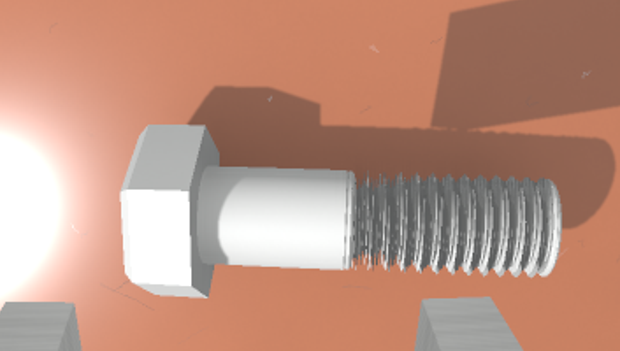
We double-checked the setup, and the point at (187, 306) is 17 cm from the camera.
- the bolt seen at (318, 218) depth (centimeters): 14
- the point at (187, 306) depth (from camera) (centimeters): 17
